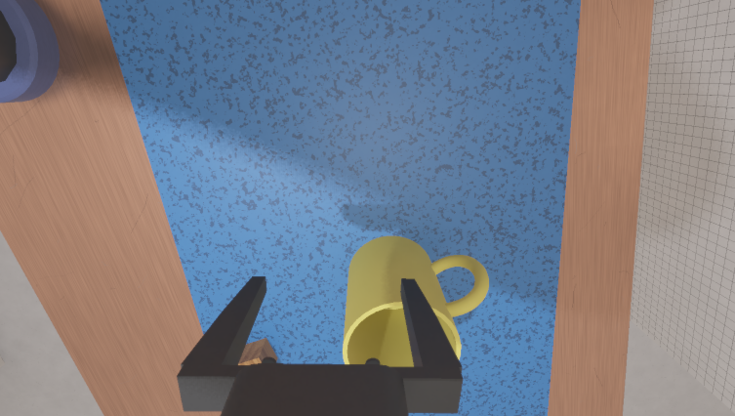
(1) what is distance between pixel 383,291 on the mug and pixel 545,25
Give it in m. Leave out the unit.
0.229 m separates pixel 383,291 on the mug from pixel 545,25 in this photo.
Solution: 0.229
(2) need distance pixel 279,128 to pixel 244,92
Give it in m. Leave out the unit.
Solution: 0.038
